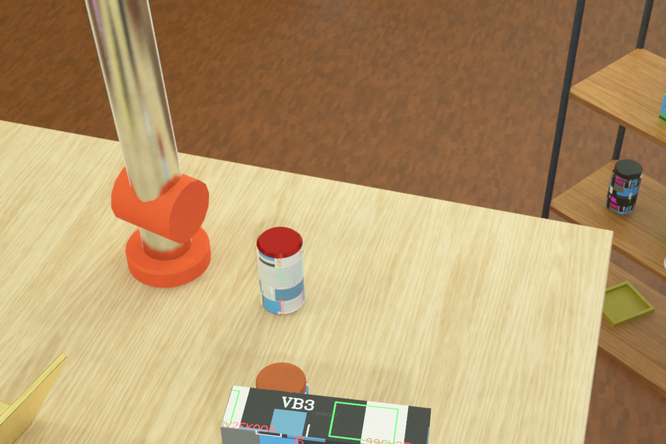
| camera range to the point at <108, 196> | 172 cm |
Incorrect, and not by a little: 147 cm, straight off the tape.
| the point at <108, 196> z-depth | 147 cm |
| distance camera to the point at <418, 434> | 86 cm |
